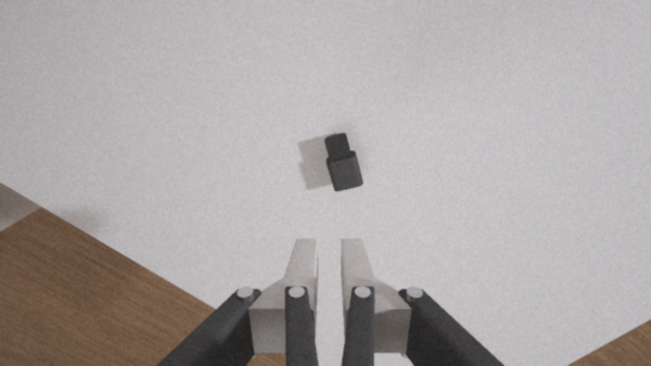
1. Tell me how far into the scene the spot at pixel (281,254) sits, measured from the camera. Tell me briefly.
Close to 25.7 centimeters.
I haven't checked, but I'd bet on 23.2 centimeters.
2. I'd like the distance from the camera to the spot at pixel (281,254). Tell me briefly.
About 25.7 centimeters from the camera.
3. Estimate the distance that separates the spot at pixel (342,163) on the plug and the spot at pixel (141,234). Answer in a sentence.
That's roughly 16.9 centimeters.
